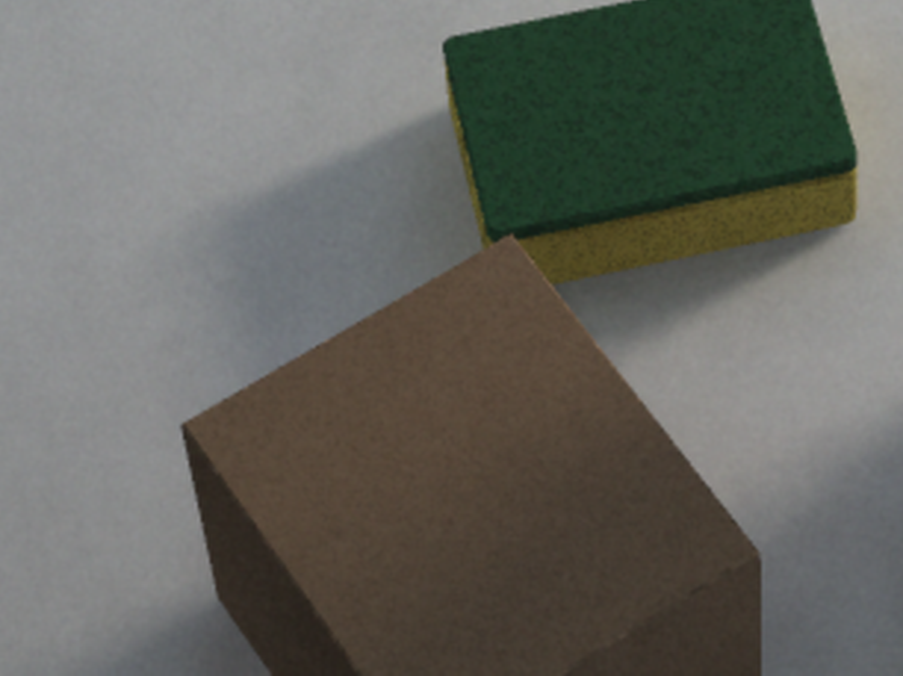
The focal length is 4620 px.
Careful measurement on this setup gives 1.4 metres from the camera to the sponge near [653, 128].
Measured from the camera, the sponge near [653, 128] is 1.4 metres away.
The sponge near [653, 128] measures 0.08 metres across.
